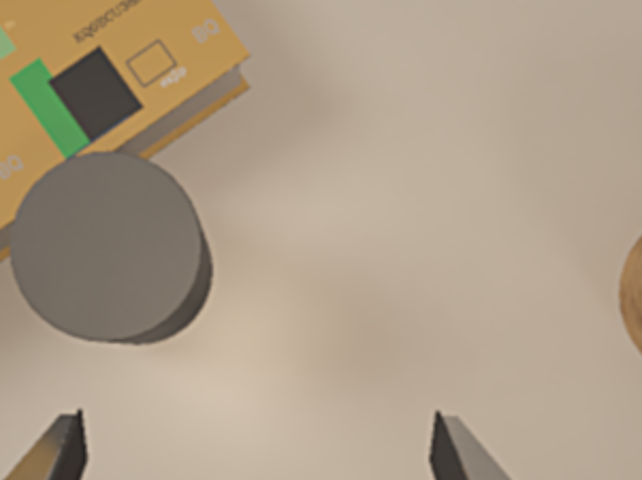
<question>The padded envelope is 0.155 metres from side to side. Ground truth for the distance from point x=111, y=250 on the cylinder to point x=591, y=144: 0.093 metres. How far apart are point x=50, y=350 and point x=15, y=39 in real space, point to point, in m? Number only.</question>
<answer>0.054</answer>
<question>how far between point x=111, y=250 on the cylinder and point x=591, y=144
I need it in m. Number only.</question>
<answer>0.093</answer>
